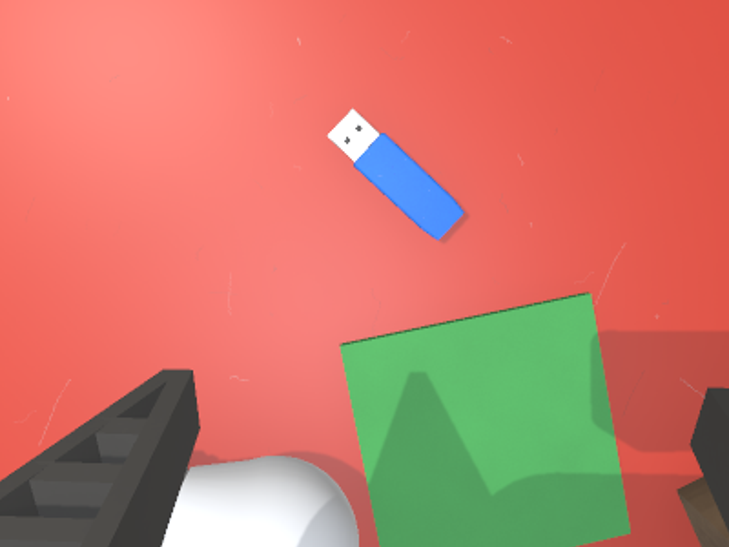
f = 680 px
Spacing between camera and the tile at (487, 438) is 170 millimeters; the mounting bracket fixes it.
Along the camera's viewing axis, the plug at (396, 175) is 156 millimeters out.
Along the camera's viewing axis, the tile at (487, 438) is 170 millimeters out.
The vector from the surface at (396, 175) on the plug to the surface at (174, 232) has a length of 54 millimeters.
